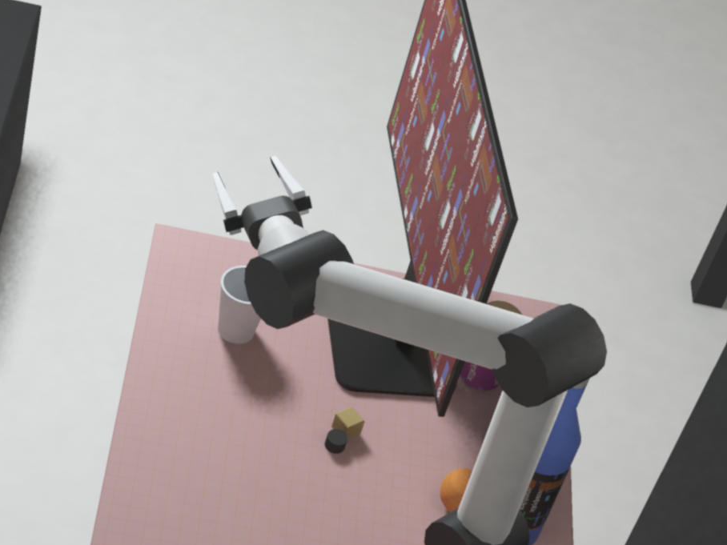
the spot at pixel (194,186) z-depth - 4.2 metres
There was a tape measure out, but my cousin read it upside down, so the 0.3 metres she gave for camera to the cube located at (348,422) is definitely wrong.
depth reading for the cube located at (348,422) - 2.5 metres
